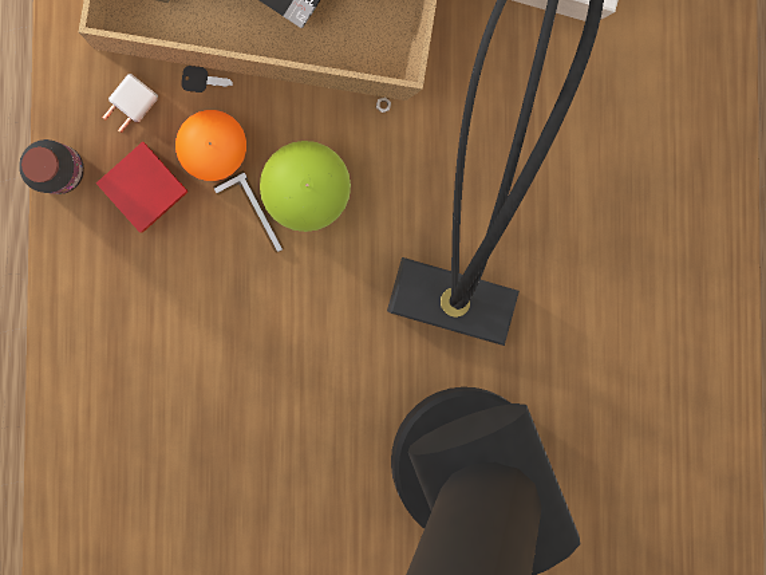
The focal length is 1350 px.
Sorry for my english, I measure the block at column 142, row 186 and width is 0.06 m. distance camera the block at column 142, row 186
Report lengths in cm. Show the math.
Real size = 6.0 cm, as given
Edges: (118, 208), (165, 166)
Size in the image = √((165 - 118)² + (208 - 166)²) = 63 px
Distance from the camera = focal length · real size / size in the image = 1350 · 6.0 / 63 = 128.6 cm
